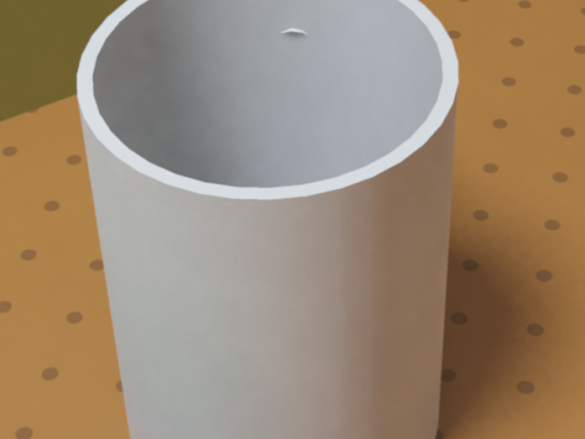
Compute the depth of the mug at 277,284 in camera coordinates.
12.1 inches.
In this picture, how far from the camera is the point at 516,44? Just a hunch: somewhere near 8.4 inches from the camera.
19.4 inches.
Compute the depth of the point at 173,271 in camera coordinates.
12.3 inches.
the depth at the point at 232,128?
14.7 inches.
